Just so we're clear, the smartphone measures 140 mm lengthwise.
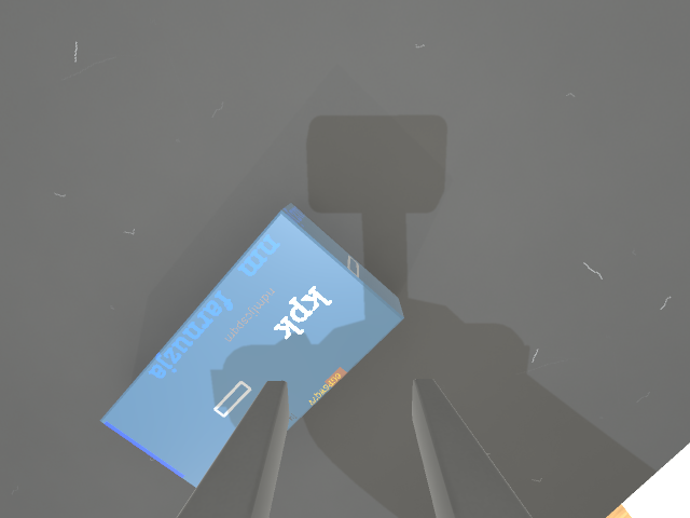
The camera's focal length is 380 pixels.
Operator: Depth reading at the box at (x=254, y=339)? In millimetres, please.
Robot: The distance between the lens and the box at (x=254, y=339) is 133 mm.
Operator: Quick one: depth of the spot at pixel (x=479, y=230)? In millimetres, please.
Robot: In camera coordinates, the spot at pixel (x=479, y=230) has a depth of 142 mm.
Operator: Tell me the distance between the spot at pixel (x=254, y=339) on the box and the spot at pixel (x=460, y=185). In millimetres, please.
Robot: A straight line from the spot at pixel (x=254, y=339) on the box to the spot at pixel (x=460, y=185) would be 92 mm long.
